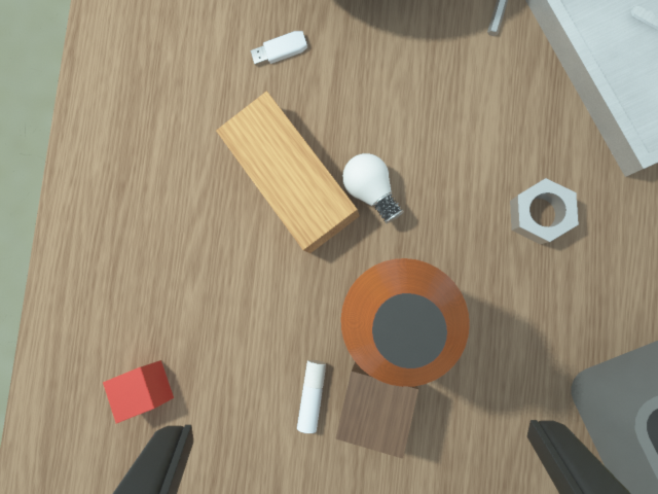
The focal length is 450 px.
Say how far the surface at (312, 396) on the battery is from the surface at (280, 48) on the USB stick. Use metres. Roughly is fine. 0.27 metres
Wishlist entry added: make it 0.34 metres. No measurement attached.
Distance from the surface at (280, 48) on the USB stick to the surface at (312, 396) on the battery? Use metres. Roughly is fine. 0.27 metres
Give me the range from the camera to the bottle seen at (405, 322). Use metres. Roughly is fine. 0.18 metres
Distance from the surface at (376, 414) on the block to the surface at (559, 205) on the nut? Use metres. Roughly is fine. 0.19 metres
